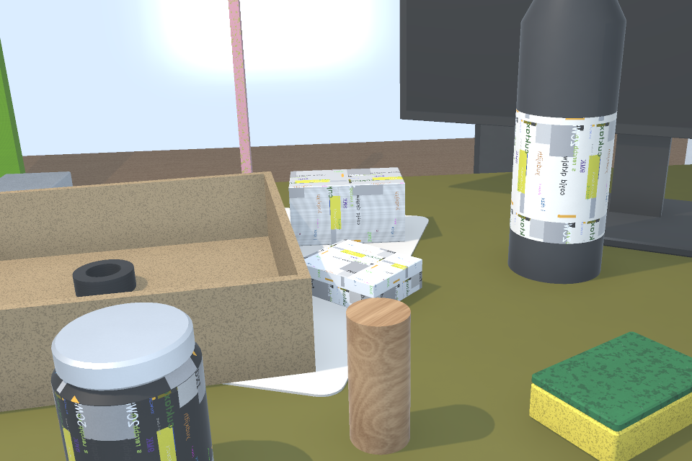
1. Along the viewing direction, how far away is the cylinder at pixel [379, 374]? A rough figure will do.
Around 41 cm.
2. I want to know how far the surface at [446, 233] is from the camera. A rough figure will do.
Around 79 cm.
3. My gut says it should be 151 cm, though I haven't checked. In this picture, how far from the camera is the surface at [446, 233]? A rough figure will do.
Around 79 cm.
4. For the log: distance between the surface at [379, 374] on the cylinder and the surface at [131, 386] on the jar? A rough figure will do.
Around 14 cm.
